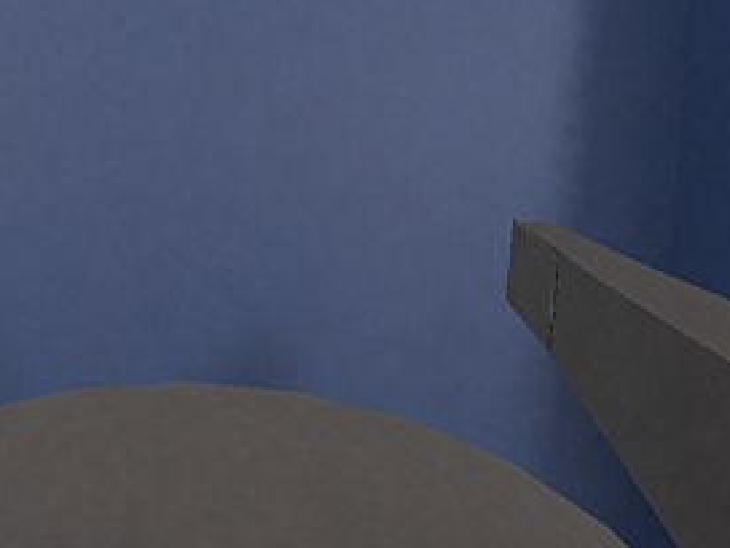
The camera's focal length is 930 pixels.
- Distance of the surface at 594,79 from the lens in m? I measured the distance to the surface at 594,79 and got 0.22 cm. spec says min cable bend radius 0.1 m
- It looks closer to 0.218 m, so I'd double-check that 0.22 cm.
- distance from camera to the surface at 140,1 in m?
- 0.183 m.
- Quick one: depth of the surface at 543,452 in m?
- 0.207 m.
